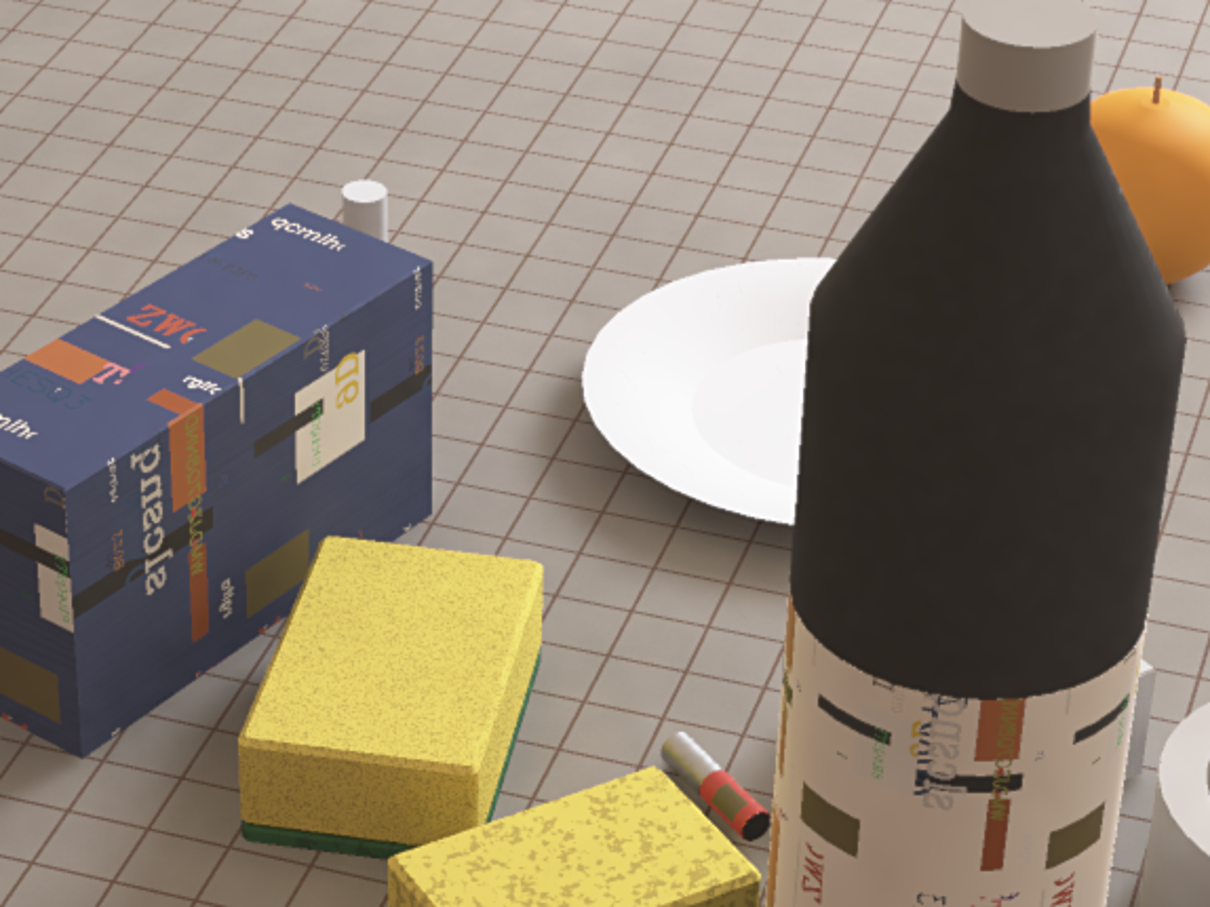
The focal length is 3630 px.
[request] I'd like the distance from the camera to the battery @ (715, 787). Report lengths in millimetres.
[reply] About 1063 millimeters.
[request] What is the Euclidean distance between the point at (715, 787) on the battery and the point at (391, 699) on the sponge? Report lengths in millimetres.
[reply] About 99 millimeters.
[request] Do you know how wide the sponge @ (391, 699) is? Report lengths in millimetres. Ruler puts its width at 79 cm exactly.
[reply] Roughly 79 millimeters. The 79 cm figure must have the wrong number or unit.
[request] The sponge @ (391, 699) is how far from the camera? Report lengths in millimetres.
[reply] About 1047 millimeters.
